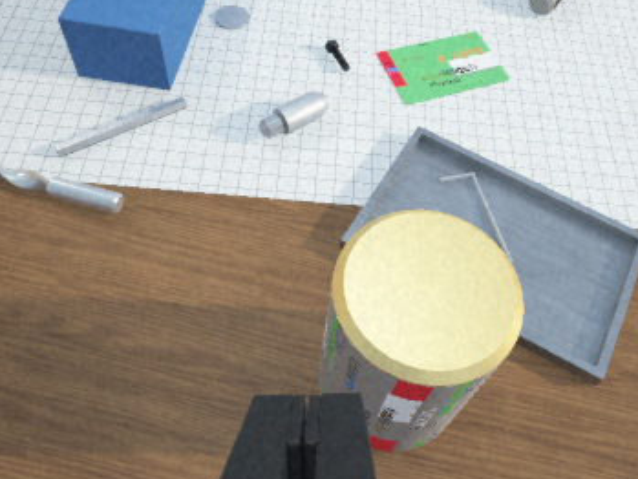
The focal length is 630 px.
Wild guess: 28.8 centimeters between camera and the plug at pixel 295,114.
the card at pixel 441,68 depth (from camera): 44.9 centimeters
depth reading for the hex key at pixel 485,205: 38.3 centimeters
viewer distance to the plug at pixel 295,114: 39.7 centimeters
